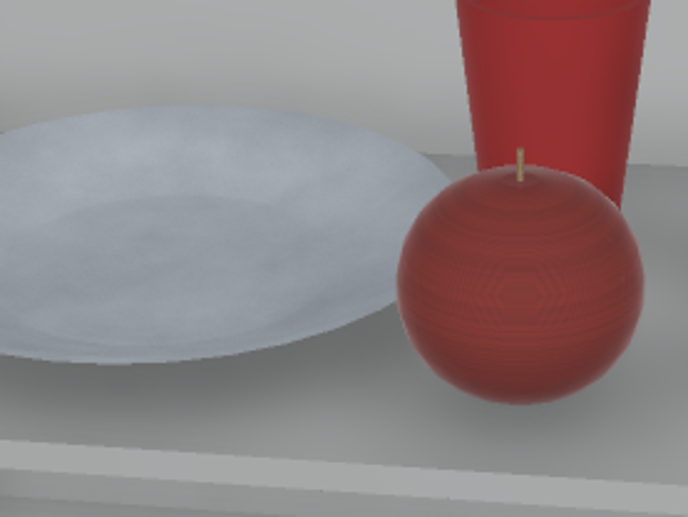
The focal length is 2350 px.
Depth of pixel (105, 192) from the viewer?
The camera is separated from pixel (105, 192) by 90.6 cm.
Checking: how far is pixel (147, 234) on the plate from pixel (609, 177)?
The segment joining pixel (147, 234) on the plate and pixel (609, 177) has a length of 17.2 cm.
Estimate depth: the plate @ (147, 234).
The camera is separated from the plate @ (147, 234) by 87.5 cm.
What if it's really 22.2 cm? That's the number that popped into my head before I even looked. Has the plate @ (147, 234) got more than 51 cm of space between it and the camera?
Yes.
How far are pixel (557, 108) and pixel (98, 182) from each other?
From pixel (557, 108) to pixel (98, 182) it is 19.1 cm.
